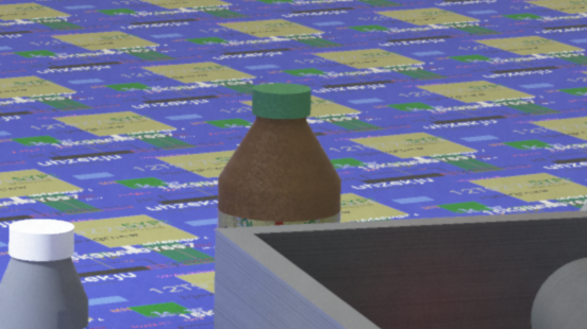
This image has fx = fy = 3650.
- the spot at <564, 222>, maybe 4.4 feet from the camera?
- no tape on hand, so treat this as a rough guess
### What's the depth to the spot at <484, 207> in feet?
Roughly 7.6 feet.

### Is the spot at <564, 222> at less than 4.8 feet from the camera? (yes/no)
No.

